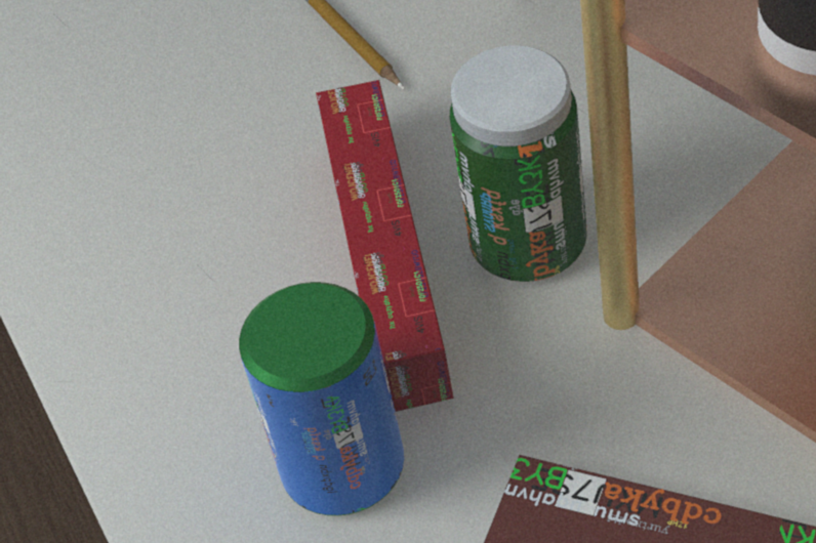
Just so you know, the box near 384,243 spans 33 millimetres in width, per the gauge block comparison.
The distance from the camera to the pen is 1054 millimetres.
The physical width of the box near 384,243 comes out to 33 millimetres.
